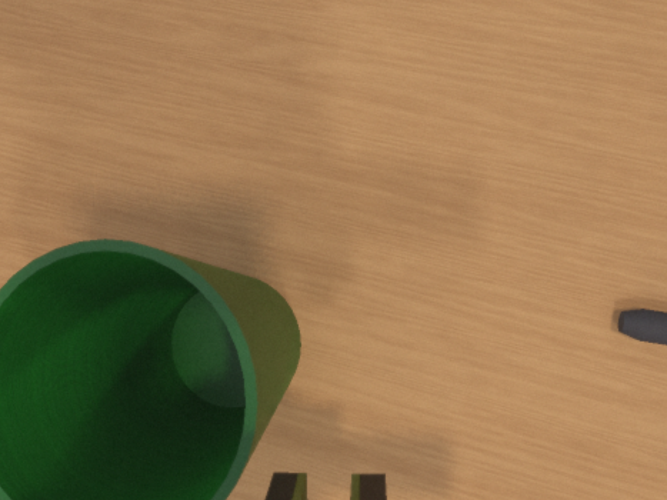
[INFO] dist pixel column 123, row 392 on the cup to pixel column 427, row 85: 16.3 centimeters
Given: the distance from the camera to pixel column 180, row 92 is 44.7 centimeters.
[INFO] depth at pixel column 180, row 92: 44.7 centimeters
